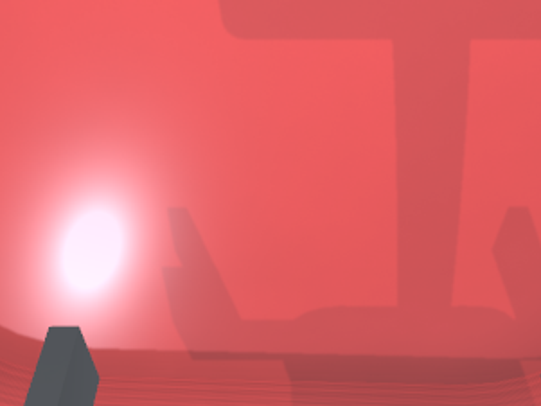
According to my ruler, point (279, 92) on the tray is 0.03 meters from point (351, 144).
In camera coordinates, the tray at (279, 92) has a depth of 0.18 meters.
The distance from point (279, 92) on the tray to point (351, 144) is 0.03 meters.
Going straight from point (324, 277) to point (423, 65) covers 0.1 meters.
